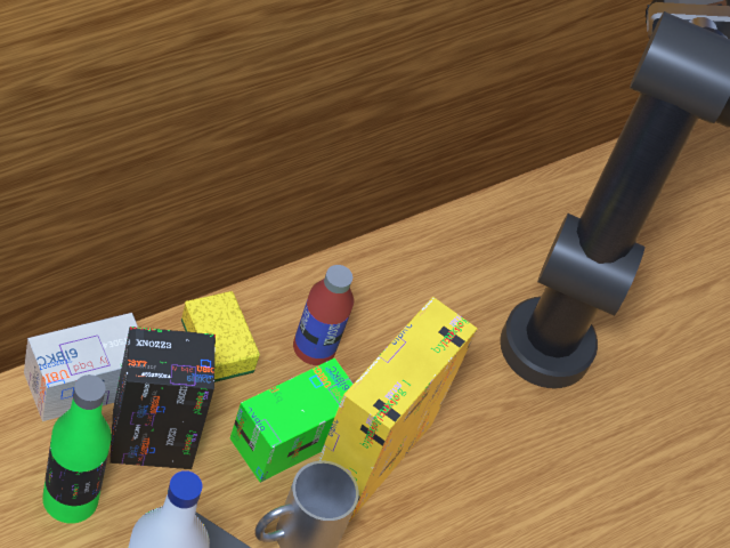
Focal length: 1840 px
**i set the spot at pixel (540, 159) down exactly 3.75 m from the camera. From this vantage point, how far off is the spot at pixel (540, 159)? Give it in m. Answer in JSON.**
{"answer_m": 3.75}

